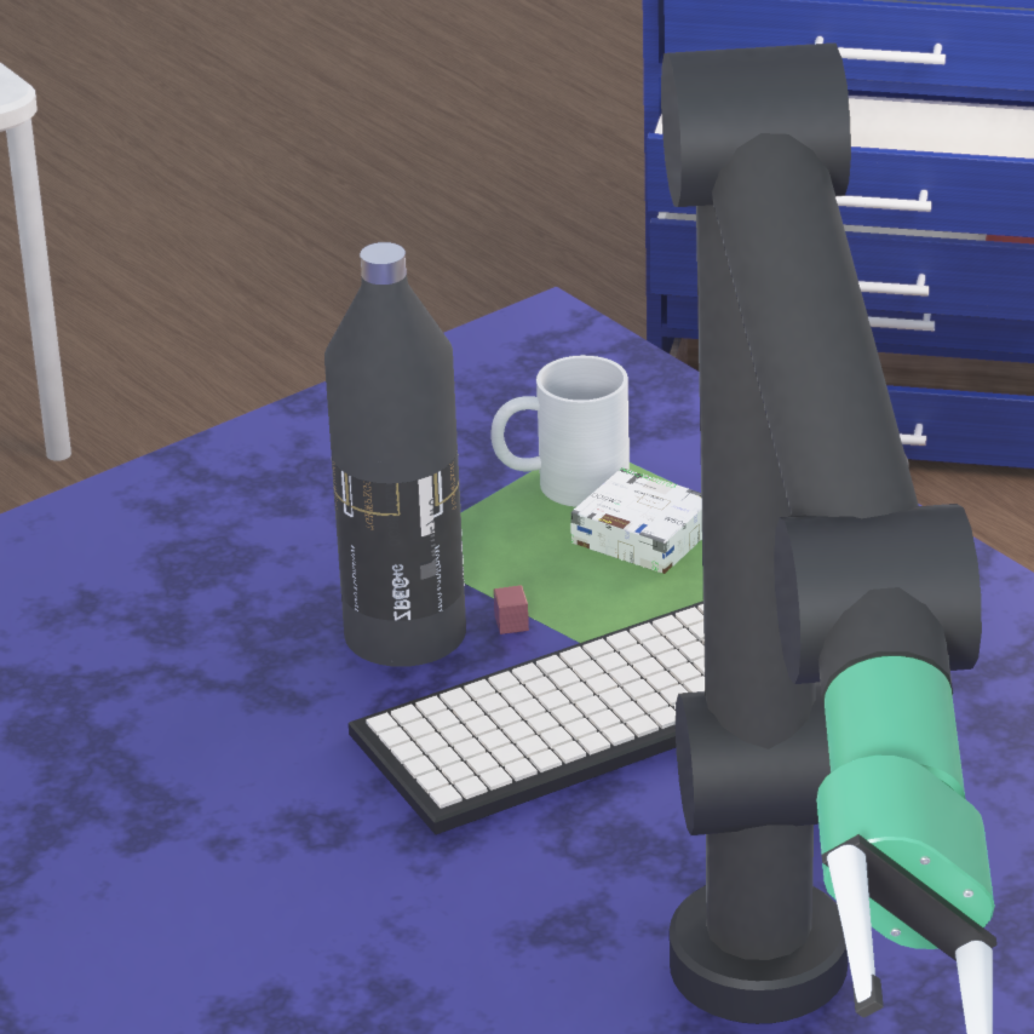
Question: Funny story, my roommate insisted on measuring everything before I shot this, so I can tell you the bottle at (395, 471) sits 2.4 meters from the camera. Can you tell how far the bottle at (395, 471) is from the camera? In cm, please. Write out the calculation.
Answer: Distance from the camera = 240.0 cm (from the question)
Answer: 240.0 cm
